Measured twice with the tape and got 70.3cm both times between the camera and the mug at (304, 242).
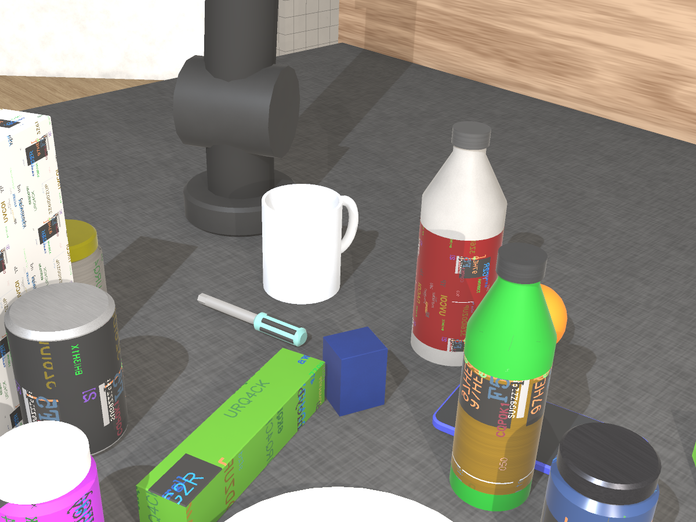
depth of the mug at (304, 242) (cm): 70.3
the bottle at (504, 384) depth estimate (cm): 47.9
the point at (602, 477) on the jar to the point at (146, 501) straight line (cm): 25.1
